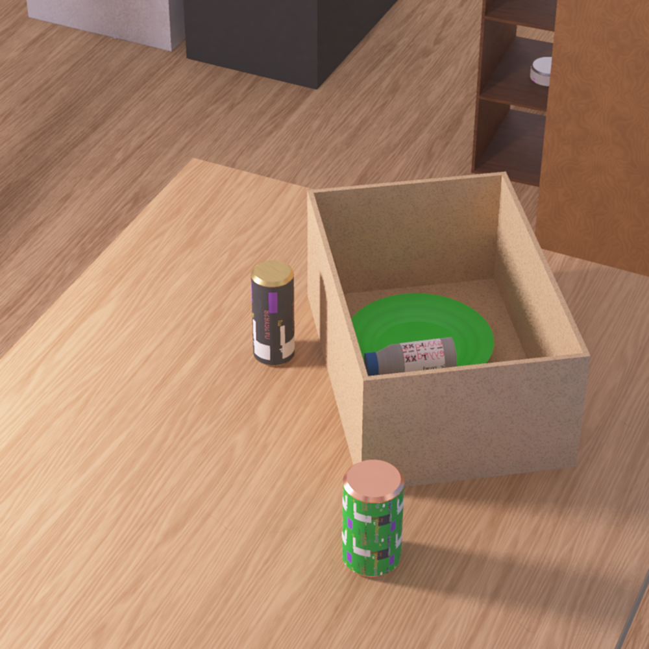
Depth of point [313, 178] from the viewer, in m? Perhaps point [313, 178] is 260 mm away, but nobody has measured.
4.04
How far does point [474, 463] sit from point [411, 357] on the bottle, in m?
0.17
